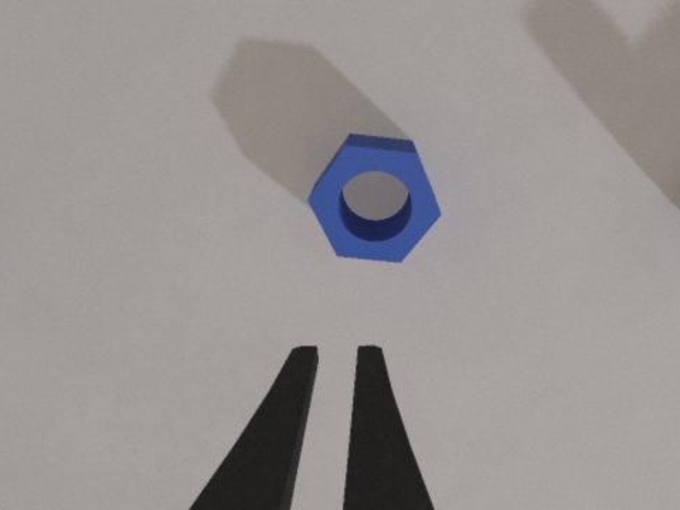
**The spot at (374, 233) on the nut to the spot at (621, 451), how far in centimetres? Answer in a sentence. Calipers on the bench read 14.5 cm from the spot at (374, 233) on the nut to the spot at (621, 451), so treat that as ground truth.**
A straight line from the spot at (374, 233) on the nut to the spot at (621, 451) would be 14.5 cm long.

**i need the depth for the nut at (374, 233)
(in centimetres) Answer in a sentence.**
The nut at (374, 233) sits 13.5 cm from the camera.

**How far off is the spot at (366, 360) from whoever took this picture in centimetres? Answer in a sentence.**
The depth of the spot at (366, 360) is 8.5 cm.

